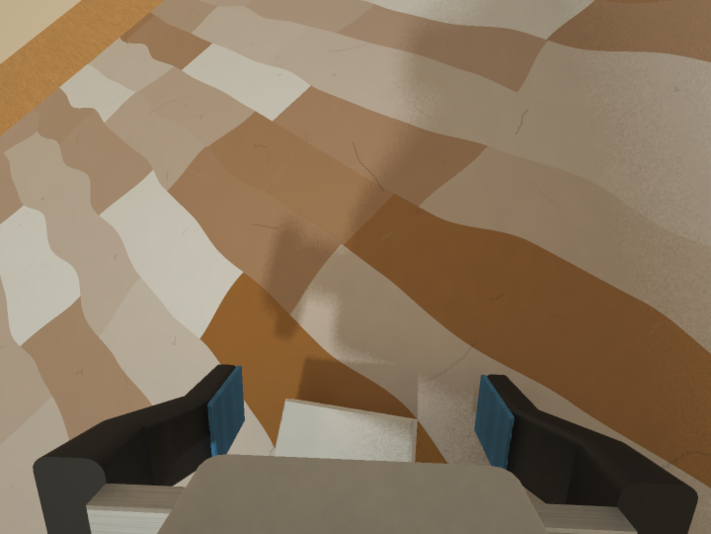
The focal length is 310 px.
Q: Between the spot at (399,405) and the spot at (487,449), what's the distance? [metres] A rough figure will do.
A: 0.04
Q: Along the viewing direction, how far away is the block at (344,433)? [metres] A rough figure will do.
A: 0.12
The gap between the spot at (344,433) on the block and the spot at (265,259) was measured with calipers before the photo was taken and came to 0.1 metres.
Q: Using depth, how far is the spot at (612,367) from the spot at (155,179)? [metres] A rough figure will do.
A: 0.29
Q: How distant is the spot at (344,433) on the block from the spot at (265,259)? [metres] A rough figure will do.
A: 0.1
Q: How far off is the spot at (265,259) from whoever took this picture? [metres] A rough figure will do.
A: 0.17
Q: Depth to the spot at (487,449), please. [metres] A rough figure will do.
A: 0.1
